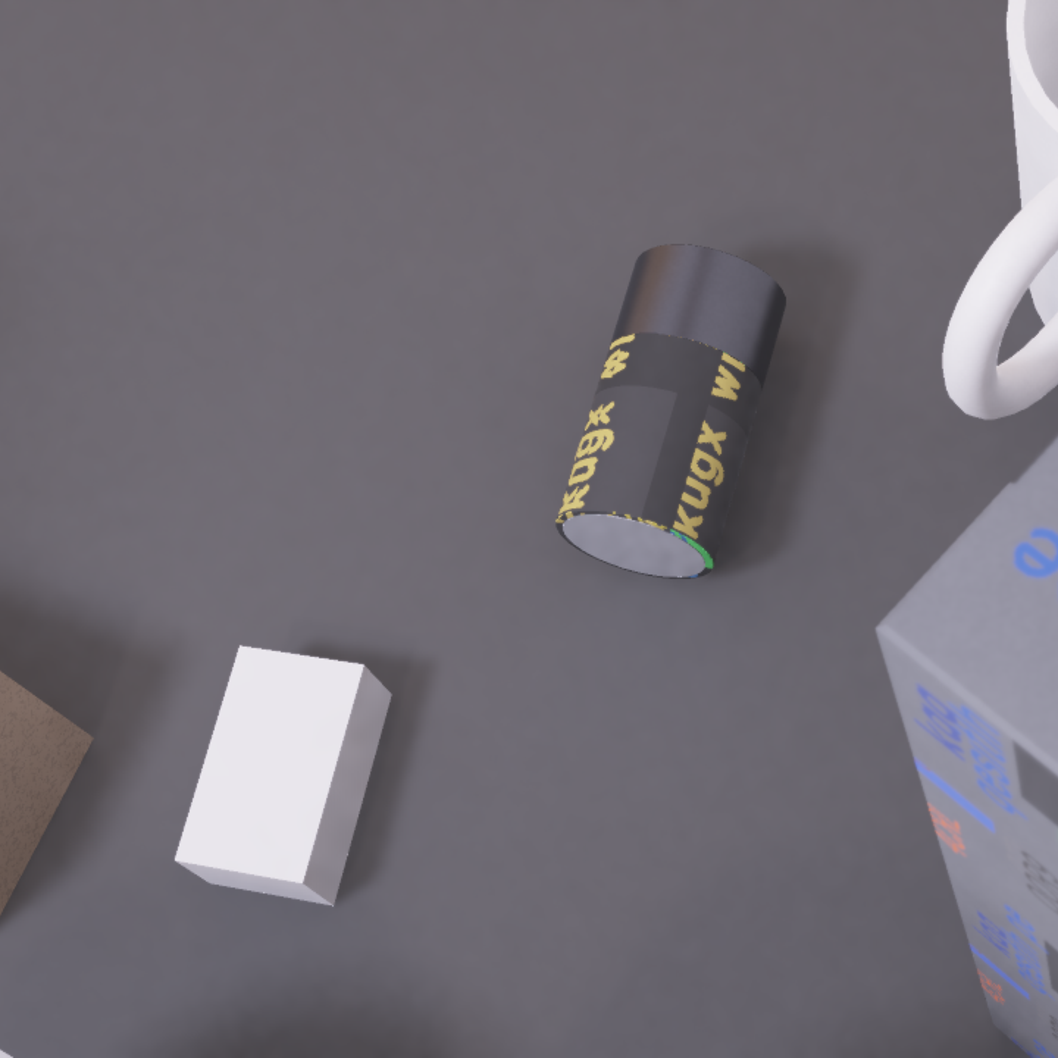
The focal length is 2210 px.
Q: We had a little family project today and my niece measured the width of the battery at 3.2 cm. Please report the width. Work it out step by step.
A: True size = 3.2 cm (your figure)
So the width is 3.2 cm.
